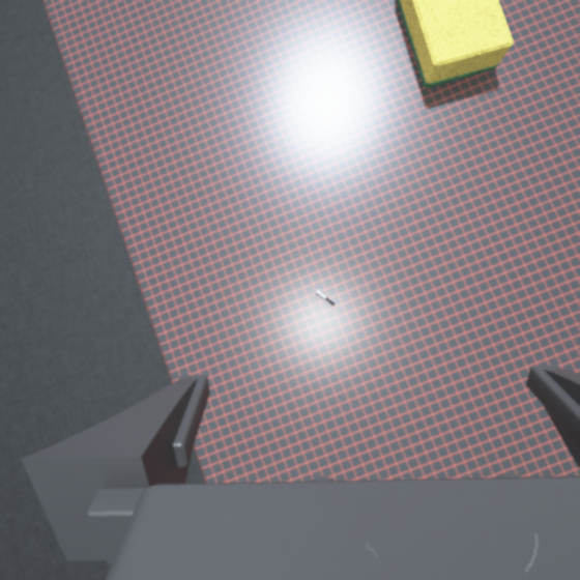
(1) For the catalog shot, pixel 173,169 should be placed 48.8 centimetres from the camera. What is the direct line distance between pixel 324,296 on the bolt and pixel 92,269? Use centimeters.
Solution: 90.3 cm
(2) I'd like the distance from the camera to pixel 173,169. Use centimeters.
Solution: 35.1 cm
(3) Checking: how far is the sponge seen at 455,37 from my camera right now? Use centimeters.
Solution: 31.2 cm
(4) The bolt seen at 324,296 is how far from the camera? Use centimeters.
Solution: 32.3 cm
